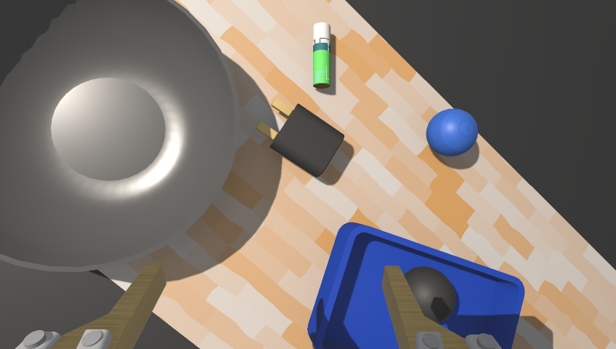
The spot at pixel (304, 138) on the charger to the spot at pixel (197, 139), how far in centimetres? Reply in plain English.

approx 7.8 centimetres

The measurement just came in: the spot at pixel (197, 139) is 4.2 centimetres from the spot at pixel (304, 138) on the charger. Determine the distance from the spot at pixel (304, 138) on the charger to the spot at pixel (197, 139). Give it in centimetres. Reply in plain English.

You said it's 4.2 centimetres.

